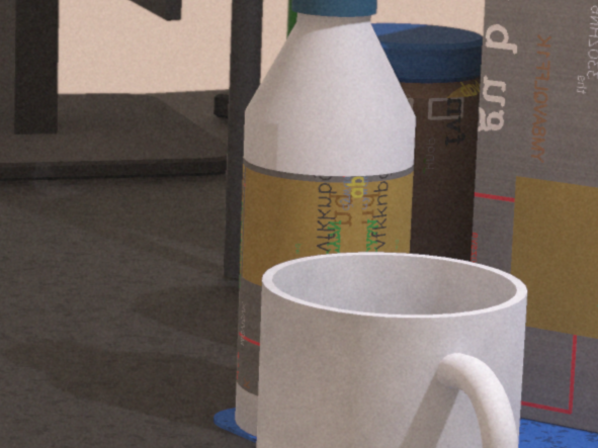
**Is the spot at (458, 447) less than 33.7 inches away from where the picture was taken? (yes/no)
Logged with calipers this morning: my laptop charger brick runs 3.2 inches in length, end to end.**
yes

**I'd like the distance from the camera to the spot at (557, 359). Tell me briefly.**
Roughly 33.2 inches.

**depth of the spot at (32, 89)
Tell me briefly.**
Approximately 52 inches.

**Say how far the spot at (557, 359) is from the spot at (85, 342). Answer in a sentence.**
It's about 8.1 inches.

